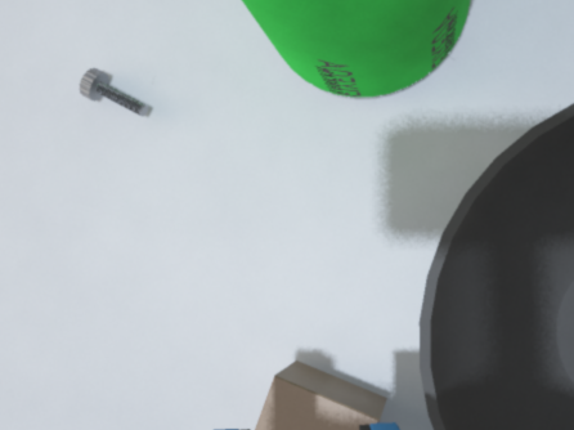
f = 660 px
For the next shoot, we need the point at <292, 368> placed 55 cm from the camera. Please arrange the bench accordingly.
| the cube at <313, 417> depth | 19.9 cm |
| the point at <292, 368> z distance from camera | 22.1 cm |
